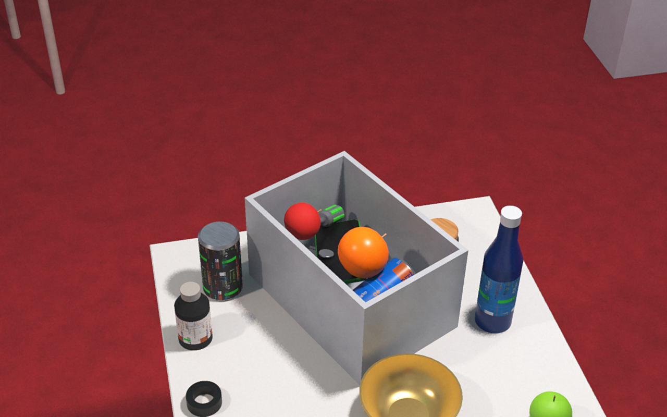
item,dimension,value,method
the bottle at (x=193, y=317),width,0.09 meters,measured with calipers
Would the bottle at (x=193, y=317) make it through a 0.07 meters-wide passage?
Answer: No.
